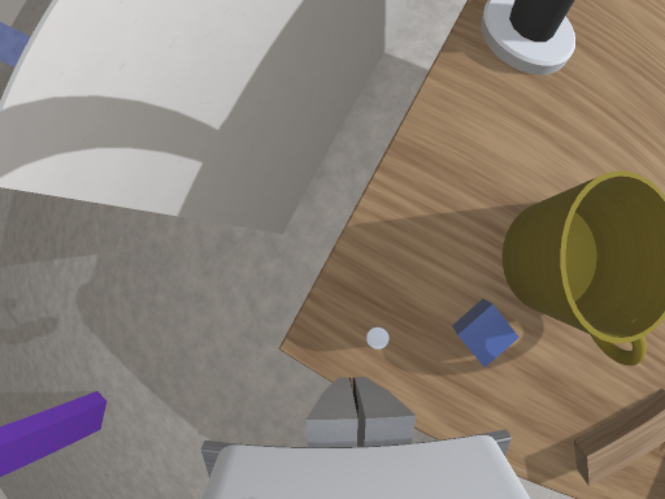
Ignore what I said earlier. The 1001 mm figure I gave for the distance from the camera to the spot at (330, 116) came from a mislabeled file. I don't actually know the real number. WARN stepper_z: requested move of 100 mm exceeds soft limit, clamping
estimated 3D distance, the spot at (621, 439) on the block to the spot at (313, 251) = 977 mm
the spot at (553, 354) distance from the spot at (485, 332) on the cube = 84 mm
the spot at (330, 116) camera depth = 966 mm
